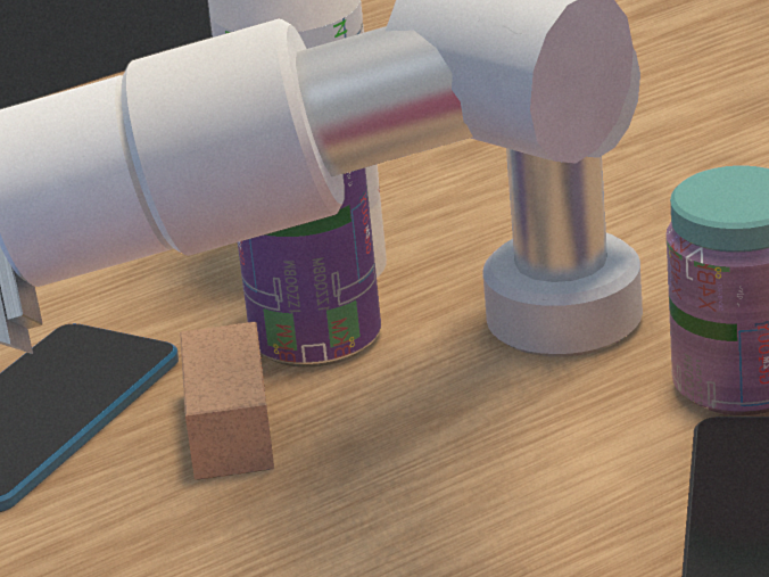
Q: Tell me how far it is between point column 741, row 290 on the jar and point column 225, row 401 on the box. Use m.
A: Between point column 741, row 290 on the jar and point column 225, row 401 on the box, the distance is 0.24 meters.
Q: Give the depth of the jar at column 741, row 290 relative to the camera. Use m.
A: The distance from the camera to the jar at column 741, row 290 is 1.132 meters.
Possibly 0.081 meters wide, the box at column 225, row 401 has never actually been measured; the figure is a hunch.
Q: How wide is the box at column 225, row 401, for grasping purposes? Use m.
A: The box at column 225, row 401 has a width of 0.036 meters.
